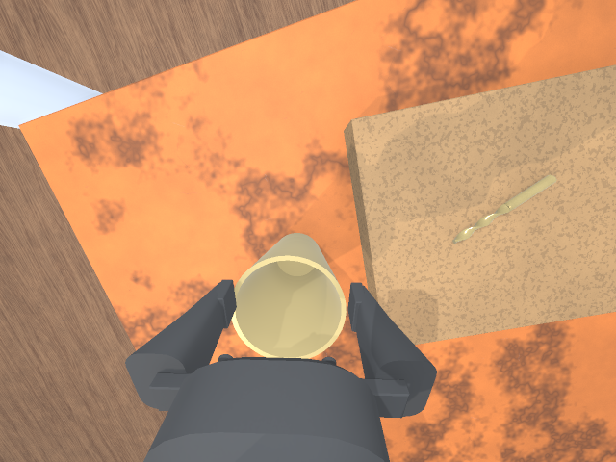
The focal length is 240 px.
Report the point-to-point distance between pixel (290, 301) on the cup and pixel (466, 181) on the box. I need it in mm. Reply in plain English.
Measured in 3D, the distance from pixel (290, 301) on the cup to pixel (466, 181) on the box is 181 millimeters.
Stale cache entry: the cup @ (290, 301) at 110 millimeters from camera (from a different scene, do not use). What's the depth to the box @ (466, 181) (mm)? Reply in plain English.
Seen from the camera, the box @ (466, 181) lies at a depth of 201 millimeters.
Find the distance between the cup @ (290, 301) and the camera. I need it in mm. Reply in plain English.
Relative to the camera, the cup @ (290, 301) sits at a depth of 217 millimeters.
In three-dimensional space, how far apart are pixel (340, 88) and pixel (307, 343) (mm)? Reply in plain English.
The 3D distance between pixel (340, 88) and pixel (307, 343) comes to 224 millimeters.
